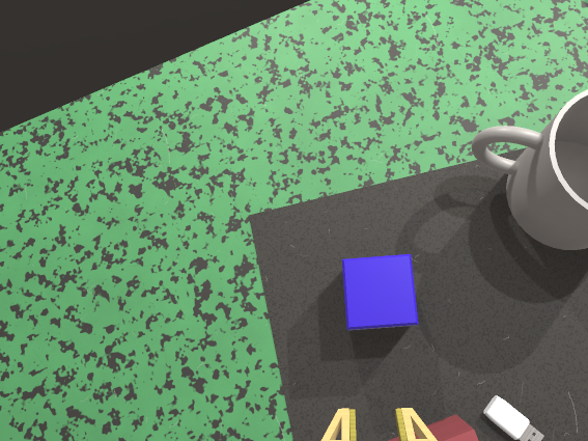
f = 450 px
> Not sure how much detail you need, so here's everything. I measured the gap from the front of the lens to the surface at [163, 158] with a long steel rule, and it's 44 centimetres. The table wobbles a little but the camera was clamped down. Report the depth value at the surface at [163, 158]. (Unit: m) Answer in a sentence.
The surface at [163, 158] sits 0.44 meters from the camera.
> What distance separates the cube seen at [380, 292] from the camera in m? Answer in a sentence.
The camera is separated from the cube seen at [380, 292] by 0.329 meters.
